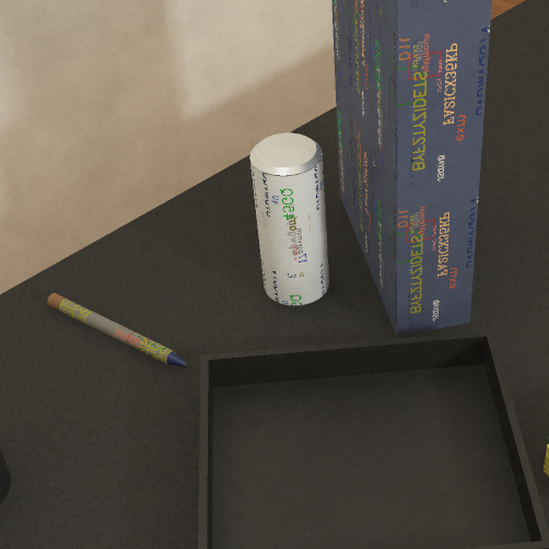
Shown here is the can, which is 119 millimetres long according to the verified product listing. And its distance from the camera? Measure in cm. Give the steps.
Actual size ≈ 11.9 cm (given)
Opposite edges: (285, 133), (294, 306)
Size in pixels = √((294 − 285)² + (306 − 133)²) = 173 px
Focal length ≈ 1060 px
Depth = focal length × actual size ÷ size in pixels = 1060 × 11.9 ÷ 173 = 72.9 cm
